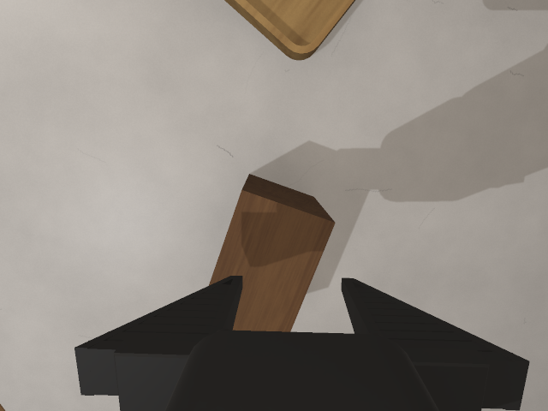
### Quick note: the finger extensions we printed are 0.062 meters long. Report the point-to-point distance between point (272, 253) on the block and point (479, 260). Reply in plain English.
About 0.163 meters, straight-line.

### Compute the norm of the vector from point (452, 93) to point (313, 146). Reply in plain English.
Looks like 0.092 meters.

